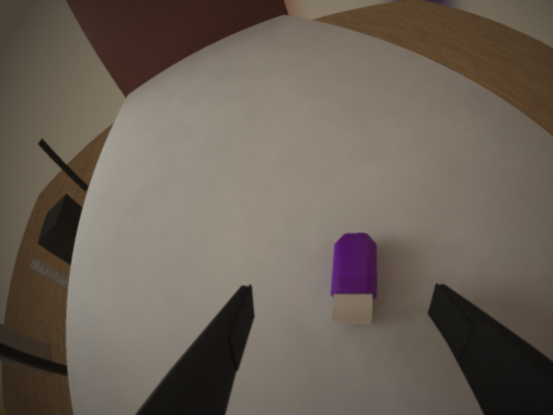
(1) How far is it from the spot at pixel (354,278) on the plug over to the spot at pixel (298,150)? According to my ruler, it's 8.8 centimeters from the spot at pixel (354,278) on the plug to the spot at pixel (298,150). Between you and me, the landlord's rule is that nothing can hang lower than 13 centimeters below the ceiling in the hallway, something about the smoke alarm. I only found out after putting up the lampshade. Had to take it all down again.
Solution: 8.8 centimeters
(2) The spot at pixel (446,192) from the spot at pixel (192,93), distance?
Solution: approx. 28.1 centimeters
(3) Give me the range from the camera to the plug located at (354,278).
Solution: approx. 8.1 centimeters
